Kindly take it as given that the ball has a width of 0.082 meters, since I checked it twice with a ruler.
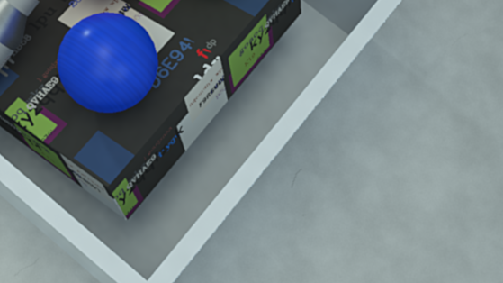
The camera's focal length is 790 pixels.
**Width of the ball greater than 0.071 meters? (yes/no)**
yes

